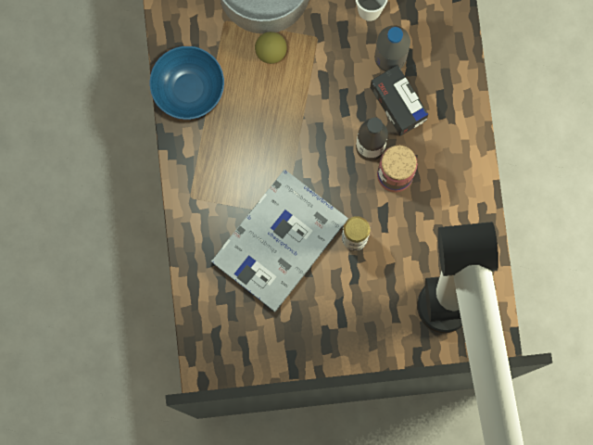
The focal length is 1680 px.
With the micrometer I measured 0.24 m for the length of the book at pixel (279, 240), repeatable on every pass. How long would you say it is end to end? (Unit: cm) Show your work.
True size = 24.0 cm (given)
Answer: 24.0 cm
